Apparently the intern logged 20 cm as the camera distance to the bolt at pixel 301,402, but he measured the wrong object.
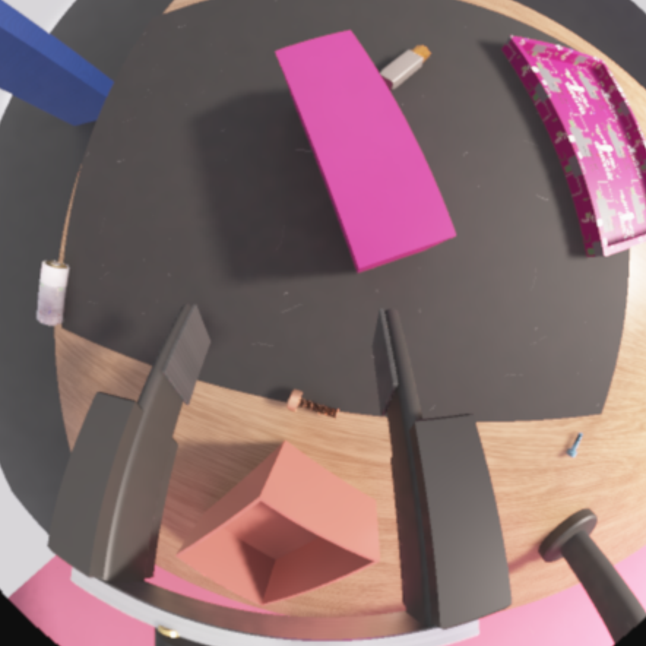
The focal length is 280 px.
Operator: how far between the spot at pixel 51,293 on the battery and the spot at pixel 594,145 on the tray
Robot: About 55 cm
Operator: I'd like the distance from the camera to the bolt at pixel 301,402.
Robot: About 18.3 cm
